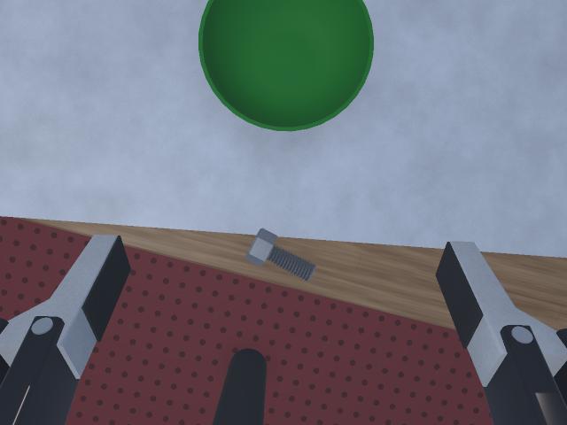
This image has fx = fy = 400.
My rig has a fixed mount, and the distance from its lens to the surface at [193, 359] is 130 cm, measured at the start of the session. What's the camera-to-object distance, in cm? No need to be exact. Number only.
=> 130
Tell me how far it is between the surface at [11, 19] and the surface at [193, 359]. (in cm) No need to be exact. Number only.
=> 110
